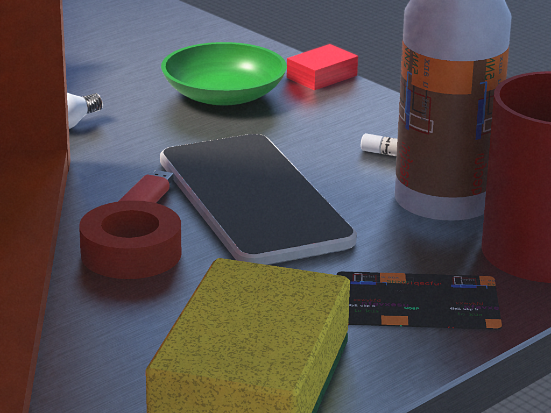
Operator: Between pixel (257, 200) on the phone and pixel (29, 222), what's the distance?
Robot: 13.4 centimetres.
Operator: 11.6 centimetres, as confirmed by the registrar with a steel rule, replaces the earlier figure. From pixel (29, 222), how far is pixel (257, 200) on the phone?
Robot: 11.6 centimetres.
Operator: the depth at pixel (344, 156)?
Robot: 87.8 centimetres.
